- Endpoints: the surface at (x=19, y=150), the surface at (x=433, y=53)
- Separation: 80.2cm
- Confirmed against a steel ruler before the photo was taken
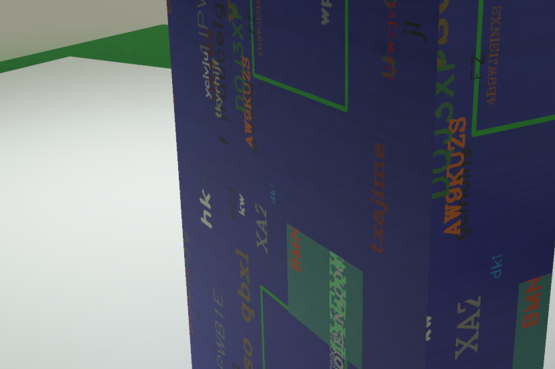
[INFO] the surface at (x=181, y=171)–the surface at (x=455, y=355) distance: 21.2cm
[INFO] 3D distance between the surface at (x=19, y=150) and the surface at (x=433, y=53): 80.2cm
